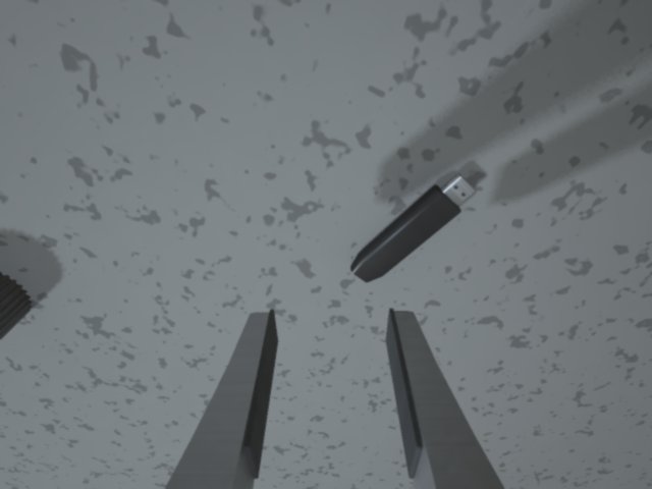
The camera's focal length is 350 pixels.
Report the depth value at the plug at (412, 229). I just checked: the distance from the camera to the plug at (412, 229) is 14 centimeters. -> That's given as 14 centimeters.
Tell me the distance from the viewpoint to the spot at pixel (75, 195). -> 14.3 centimeters from the camera.
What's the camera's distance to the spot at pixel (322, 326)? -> That's 18.2 centimeters.
